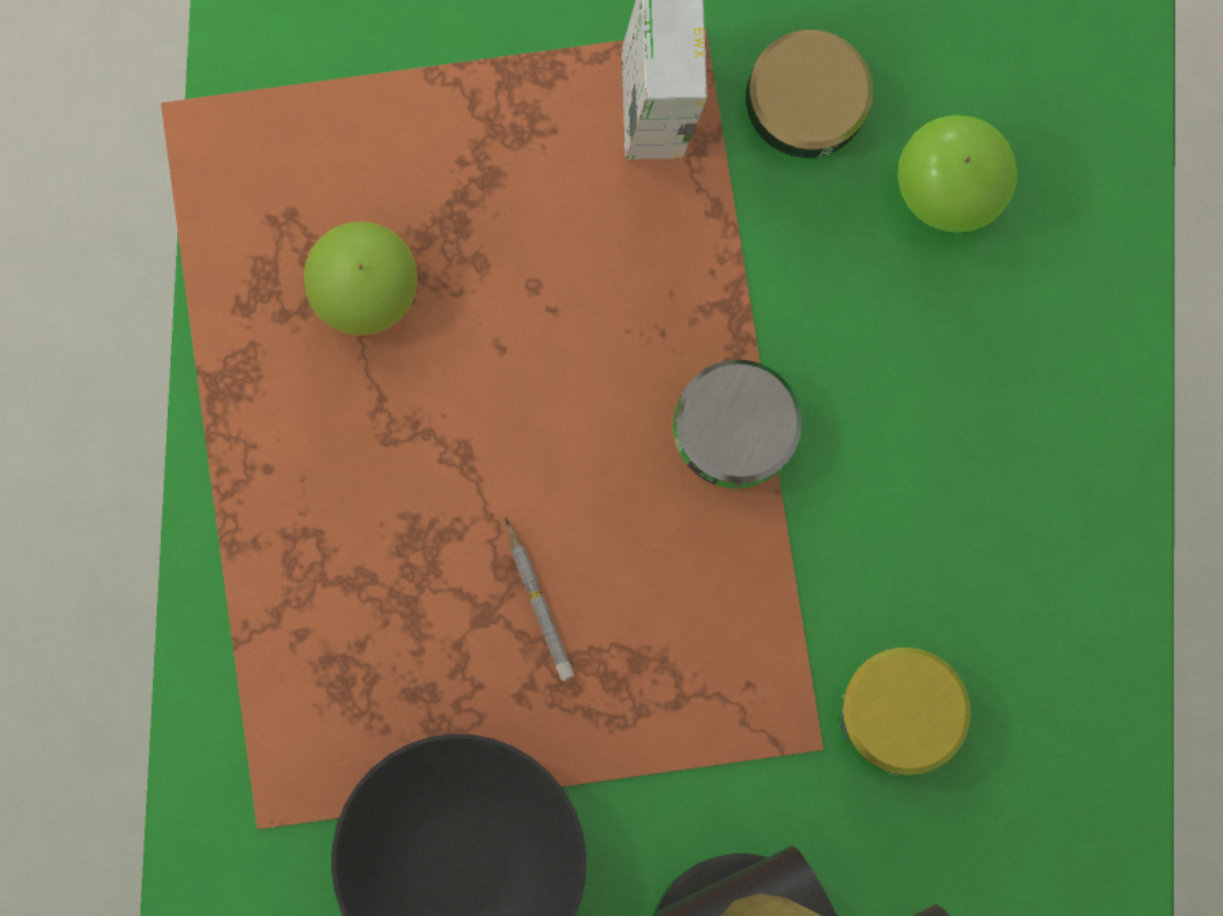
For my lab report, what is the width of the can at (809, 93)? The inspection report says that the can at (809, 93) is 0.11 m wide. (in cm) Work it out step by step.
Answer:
Physical size = 11.0 cm (from the question)
Answer: 11.0 cm
